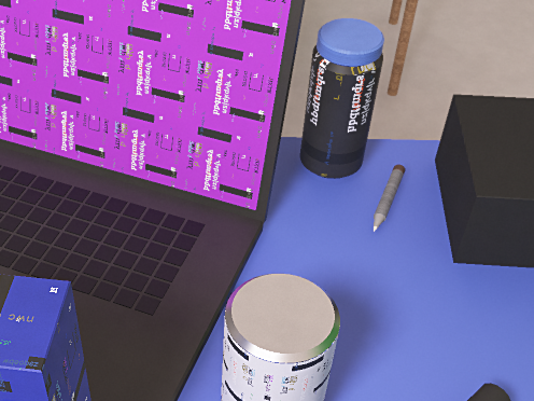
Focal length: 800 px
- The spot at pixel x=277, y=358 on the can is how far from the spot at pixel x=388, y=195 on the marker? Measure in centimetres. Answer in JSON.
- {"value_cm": 29.8}
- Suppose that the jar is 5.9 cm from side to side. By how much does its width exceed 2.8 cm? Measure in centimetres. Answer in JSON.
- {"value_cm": 3.1}
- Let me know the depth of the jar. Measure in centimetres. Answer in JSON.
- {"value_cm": 69.3}
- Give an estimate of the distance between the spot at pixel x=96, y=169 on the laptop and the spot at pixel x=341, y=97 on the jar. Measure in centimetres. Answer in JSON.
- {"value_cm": 23.5}
